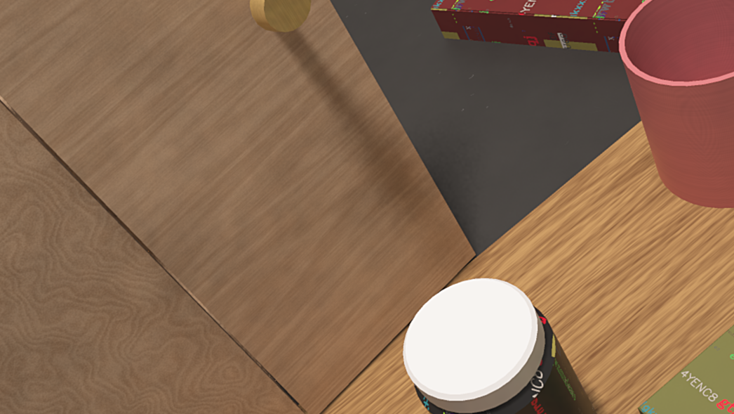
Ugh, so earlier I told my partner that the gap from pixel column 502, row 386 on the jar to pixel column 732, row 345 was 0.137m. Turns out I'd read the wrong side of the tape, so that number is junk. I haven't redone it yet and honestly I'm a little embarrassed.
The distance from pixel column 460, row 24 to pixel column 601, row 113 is 0.161m.
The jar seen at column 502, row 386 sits 0.383m from the camera.
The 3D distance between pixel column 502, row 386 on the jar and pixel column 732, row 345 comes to 0.132m.
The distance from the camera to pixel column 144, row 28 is 0.393m.
